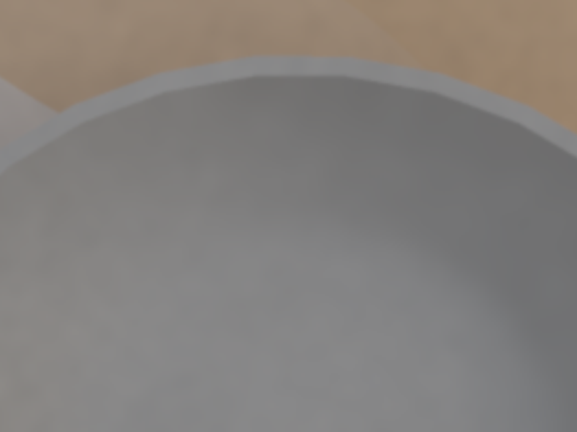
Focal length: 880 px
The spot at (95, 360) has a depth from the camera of 18 centimetres.
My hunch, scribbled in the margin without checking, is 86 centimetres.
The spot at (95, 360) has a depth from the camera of 18 centimetres.
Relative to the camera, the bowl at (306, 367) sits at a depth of 18 centimetres.
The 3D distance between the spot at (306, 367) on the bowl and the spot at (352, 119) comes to 6 centimetres.
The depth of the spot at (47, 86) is 18 centimetres.
